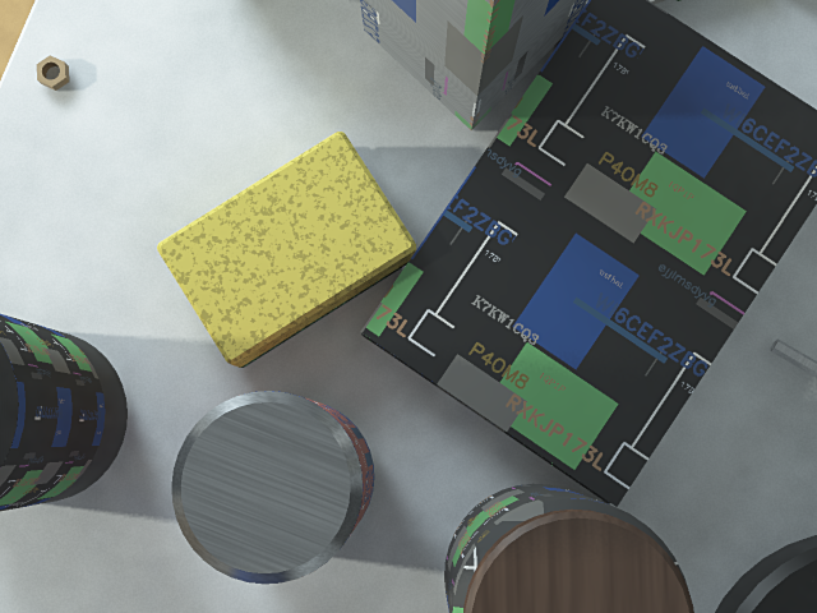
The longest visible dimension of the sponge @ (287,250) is 9.3 centimetres.
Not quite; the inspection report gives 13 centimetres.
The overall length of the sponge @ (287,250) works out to 13 centimetres.
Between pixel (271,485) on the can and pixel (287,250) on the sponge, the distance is 18.4 centimetres.
